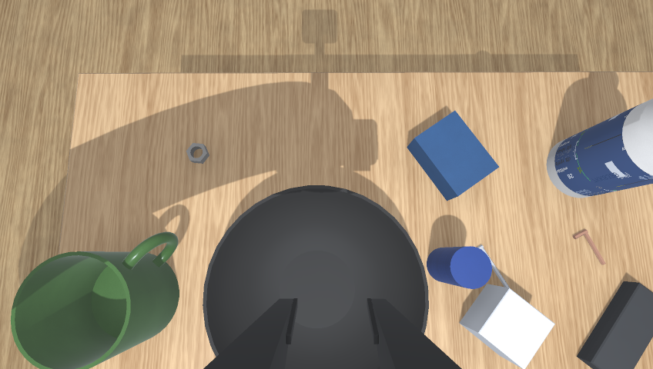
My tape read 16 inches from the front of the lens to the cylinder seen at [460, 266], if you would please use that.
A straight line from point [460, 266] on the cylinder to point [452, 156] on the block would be 5.6 inches long.
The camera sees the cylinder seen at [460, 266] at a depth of 16 inches.
